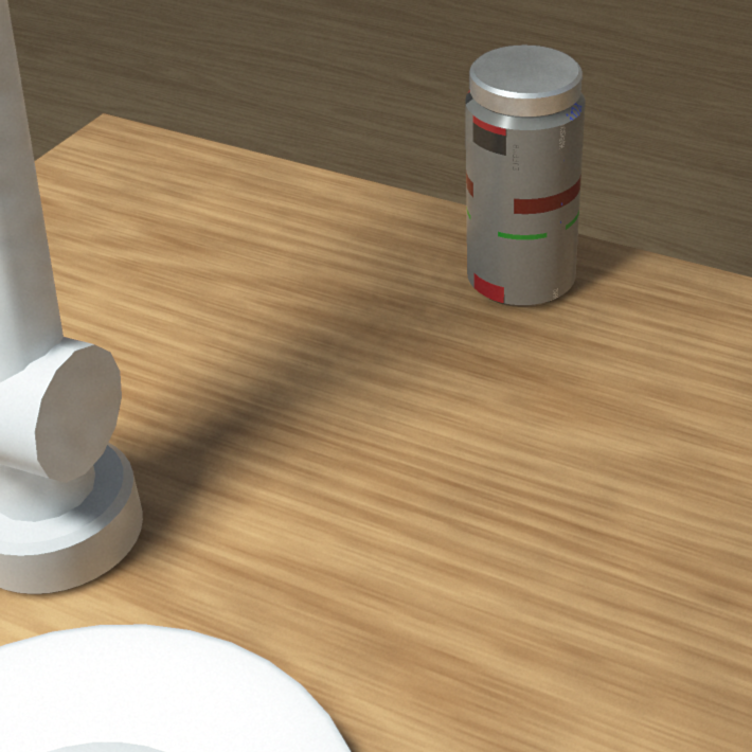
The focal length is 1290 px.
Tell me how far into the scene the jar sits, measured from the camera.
The depth is 28.8in.
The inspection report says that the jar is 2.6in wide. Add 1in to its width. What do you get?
Going by the figure you gave, it's 3.6in.
